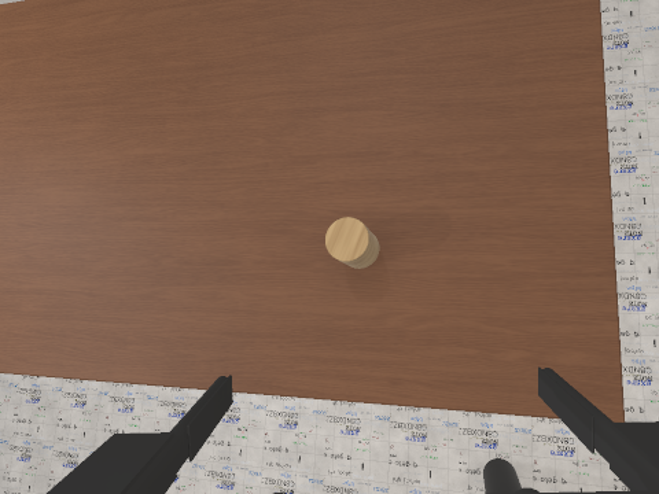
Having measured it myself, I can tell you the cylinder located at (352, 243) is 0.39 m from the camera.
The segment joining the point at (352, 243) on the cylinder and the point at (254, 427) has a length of 1.098 m.
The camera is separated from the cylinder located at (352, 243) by 0.39 m.
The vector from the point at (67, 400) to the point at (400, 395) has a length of 1.494 m.
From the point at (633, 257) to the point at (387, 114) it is 0.987 m.
